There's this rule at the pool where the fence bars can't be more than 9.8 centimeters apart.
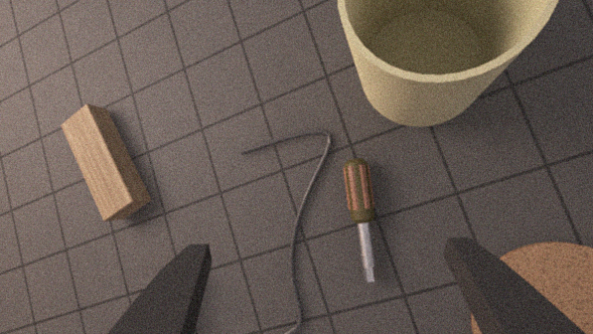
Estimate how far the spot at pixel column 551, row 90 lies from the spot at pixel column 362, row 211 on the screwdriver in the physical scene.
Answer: About 14.5 centimeters.
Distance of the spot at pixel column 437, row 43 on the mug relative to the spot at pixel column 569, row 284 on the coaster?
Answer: About 17.6 centimeters.
